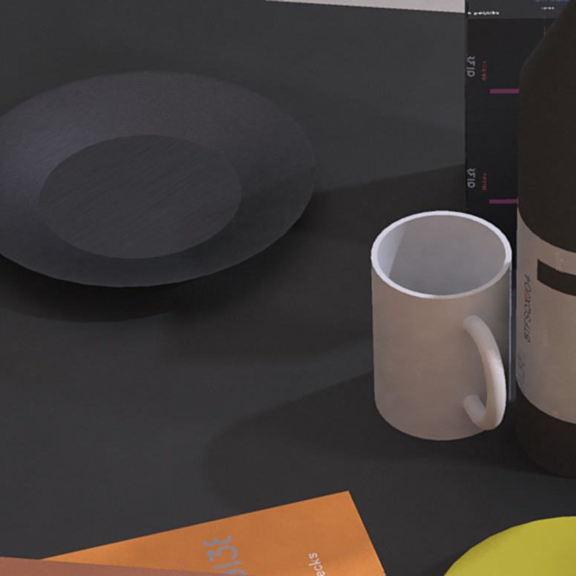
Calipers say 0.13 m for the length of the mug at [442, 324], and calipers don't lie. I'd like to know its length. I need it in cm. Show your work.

Physical size ≈ 13.0 cm (as stated)
There's nothing to calculate: the length is 13.0 cm.
